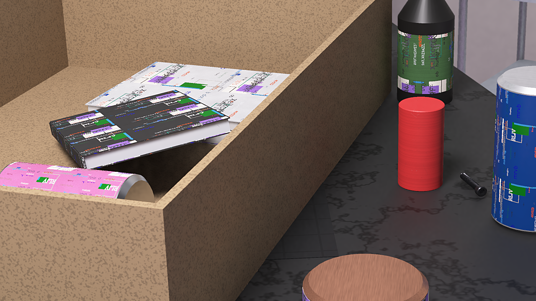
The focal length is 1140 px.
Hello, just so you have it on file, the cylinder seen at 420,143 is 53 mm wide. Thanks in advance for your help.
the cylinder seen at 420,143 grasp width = 53 mm.
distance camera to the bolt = 1353 mm.
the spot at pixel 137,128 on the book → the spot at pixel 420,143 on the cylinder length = 336 mm.
